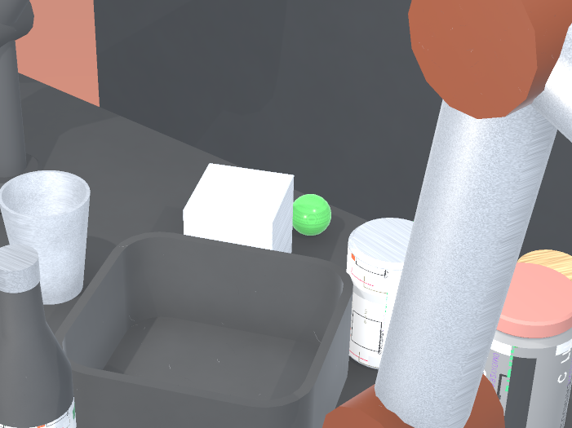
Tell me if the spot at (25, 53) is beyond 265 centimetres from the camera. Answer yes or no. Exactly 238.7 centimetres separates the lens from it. No.
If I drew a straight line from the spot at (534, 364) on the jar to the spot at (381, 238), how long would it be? Approx. 14.6 centimetres.
